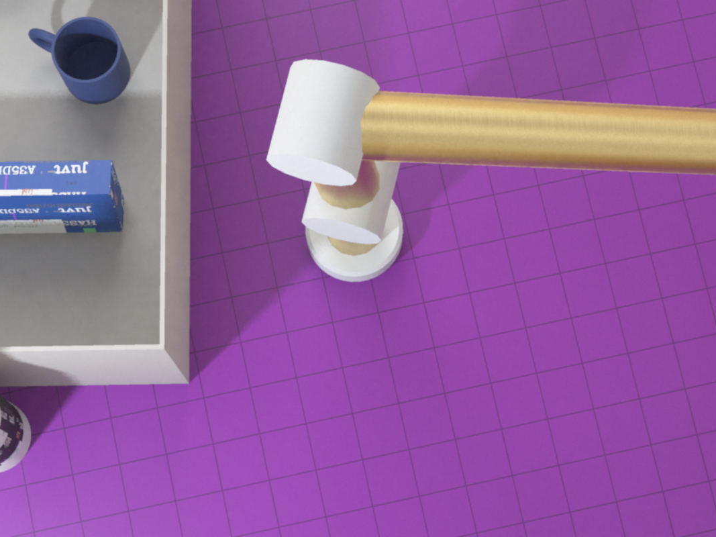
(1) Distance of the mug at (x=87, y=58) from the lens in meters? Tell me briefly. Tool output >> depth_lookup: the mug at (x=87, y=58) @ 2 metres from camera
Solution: That's given as 2 metres.
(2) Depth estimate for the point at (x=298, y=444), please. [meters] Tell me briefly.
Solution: The depth is 1.91 metres.
